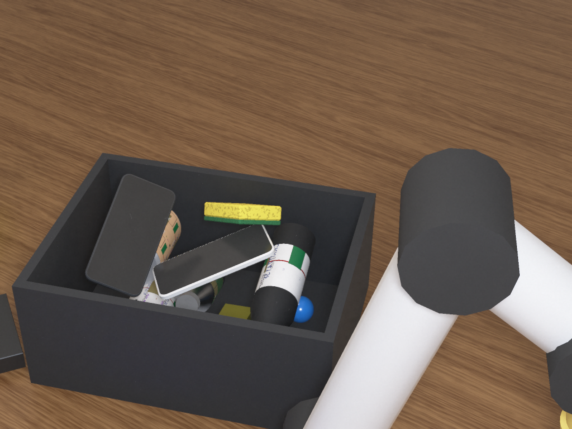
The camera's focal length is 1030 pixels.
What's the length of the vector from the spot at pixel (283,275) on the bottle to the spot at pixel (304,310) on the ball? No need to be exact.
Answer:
9 cm.
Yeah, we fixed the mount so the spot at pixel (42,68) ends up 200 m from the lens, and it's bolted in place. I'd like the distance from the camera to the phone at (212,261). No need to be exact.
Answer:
135 cm.
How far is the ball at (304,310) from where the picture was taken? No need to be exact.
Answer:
143 cm.
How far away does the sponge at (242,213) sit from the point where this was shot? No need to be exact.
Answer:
134 cm.
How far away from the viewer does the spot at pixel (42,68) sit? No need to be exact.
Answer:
200 m can't be right. It looks like about 202 cm.
